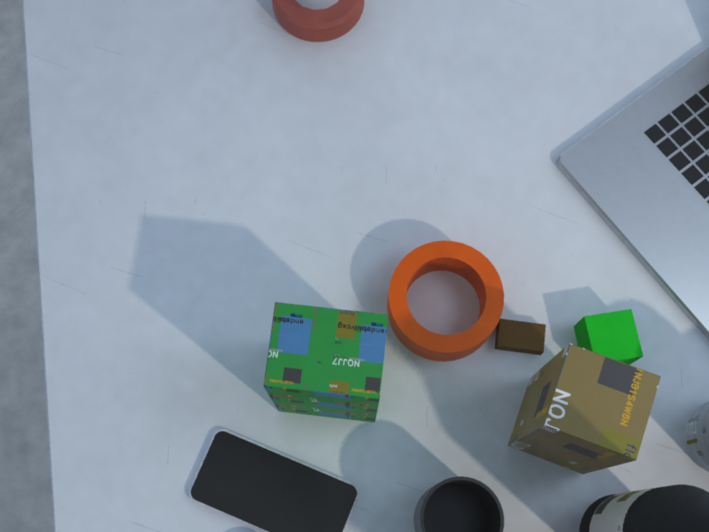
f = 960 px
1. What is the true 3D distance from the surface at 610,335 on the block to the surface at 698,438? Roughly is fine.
12 cm
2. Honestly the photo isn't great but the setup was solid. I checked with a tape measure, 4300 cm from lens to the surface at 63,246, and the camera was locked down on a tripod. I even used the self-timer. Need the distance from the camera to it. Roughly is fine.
I think there's been a mix-up: it looks like 98 cm, not 4300 cm.
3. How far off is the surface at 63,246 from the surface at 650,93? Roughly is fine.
63 cm
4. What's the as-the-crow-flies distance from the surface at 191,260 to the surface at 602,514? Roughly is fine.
46 cm
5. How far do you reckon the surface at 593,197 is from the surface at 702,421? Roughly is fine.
24 cm
